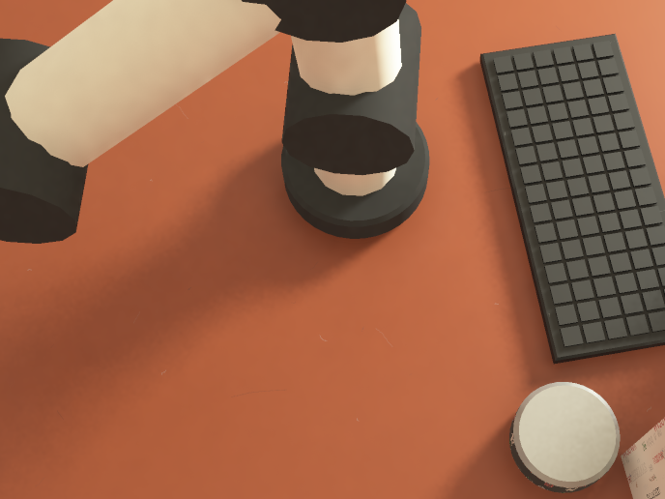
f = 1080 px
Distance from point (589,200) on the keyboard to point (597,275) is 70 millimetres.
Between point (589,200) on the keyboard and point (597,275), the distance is 70 millimetres.
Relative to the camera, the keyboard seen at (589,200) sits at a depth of 944 millimetres.
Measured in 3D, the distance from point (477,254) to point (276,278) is 178 millimetres.
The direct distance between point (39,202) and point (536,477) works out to 432 millimetres.
